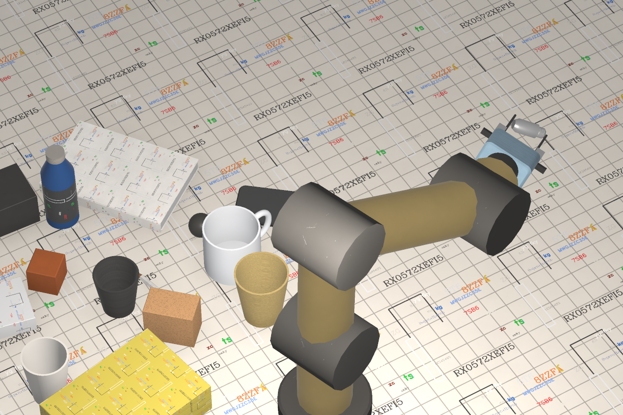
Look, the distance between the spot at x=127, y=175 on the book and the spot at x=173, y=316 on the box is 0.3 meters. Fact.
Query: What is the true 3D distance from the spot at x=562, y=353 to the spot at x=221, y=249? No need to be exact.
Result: 0.5 meters
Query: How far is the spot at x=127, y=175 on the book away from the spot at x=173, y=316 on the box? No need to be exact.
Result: 0.3 meters
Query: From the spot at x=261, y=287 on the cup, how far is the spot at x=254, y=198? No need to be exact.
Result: 0.2 meters
